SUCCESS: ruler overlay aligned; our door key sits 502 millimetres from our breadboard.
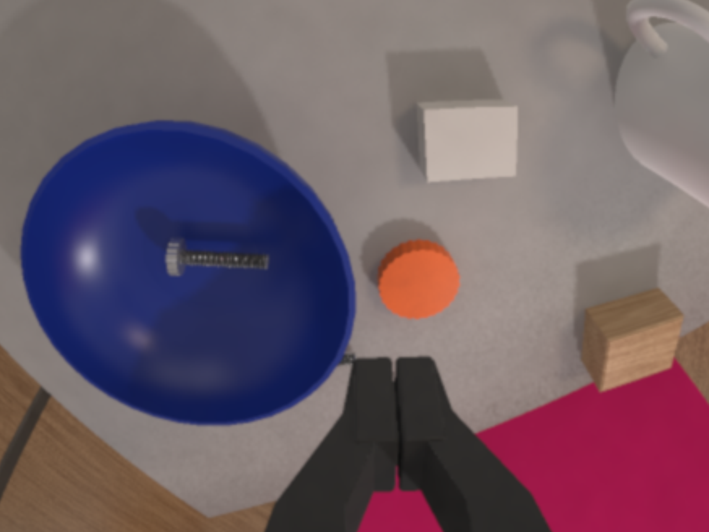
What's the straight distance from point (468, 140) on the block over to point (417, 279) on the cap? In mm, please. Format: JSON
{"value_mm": 78}

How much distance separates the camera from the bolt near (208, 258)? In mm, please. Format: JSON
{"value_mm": 212}

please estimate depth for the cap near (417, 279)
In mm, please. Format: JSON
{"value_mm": 231}

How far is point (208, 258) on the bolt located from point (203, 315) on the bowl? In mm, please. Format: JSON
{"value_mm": 47}

